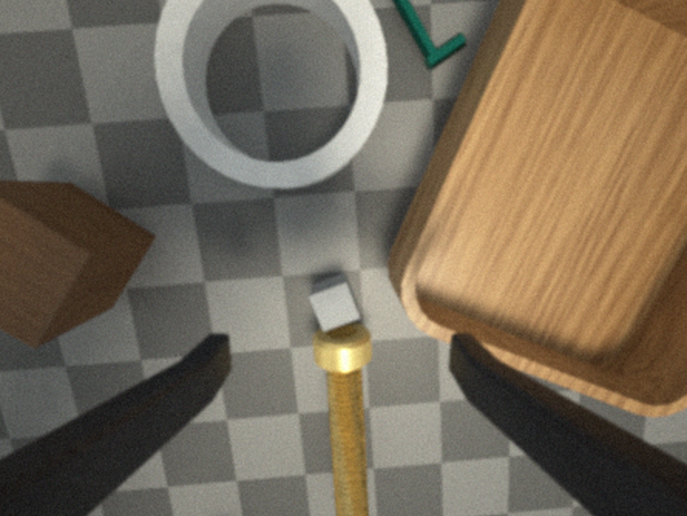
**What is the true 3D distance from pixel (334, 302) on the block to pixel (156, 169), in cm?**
11.5 cm

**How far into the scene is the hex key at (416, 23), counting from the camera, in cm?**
14.7 cm

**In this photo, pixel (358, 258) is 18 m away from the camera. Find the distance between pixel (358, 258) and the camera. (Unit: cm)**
About 17.7 cm, going by the photo. Is 18 m a typo?

